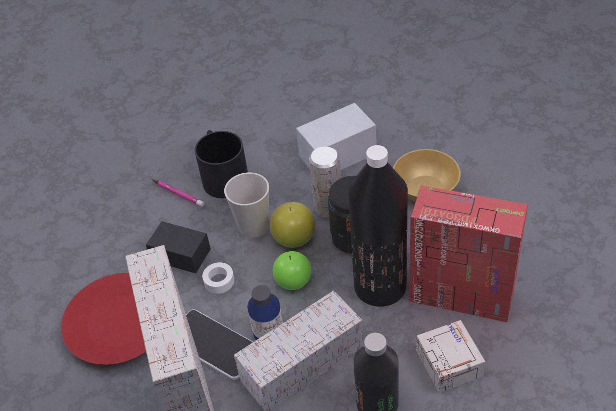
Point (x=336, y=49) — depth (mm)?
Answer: 1888 mm
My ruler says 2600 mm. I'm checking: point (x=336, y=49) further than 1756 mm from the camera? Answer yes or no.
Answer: yes
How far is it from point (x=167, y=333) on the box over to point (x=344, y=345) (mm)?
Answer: 506 mm
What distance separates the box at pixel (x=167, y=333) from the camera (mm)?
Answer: 1438 mm
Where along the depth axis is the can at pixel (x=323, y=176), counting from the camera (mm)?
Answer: 2032 mm
